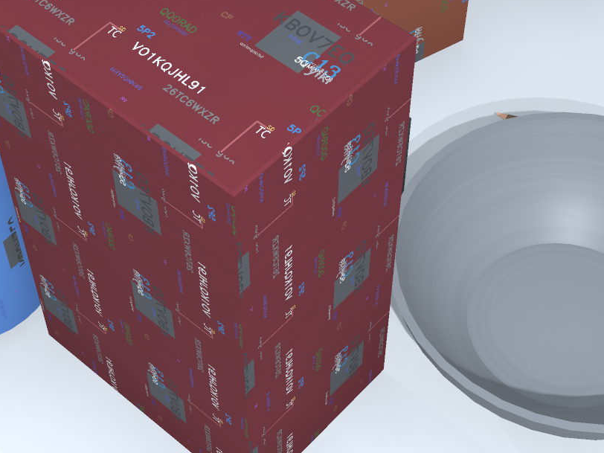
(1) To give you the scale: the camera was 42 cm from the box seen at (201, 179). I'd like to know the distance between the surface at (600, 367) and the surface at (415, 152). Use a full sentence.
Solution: The segment joining the surface at (600, 367) and the surface at (415, 152) has a length of 15.1 cm.
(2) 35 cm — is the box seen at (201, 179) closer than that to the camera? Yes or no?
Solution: No
